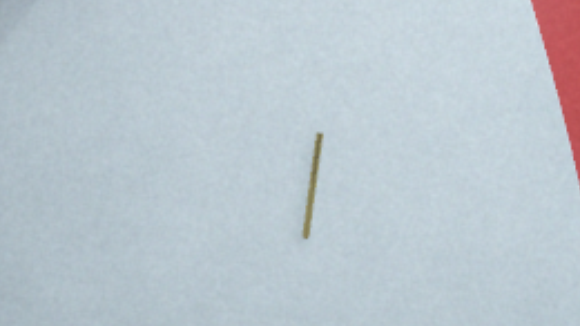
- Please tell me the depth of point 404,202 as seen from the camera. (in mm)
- 412 millimetres
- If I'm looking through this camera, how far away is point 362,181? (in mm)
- 411 millimetres
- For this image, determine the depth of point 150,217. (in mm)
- 417 millimetres
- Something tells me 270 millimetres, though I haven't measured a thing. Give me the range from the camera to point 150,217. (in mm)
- 417 millimetres
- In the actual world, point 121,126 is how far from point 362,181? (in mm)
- 177 millimetres
